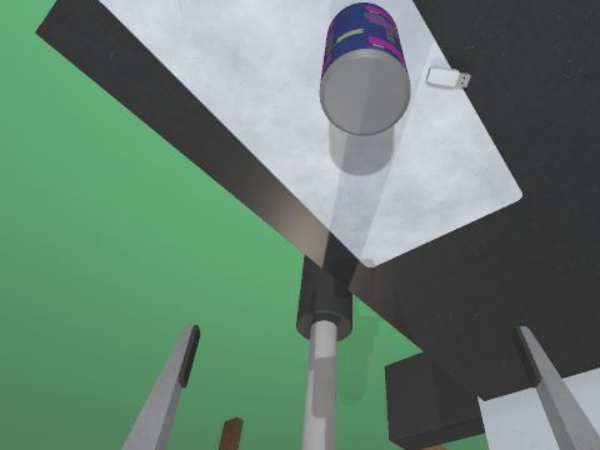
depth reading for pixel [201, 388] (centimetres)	258.6
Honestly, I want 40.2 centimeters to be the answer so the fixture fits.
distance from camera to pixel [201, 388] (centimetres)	258.6
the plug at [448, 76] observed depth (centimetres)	39.7
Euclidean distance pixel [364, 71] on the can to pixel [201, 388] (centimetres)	261.7
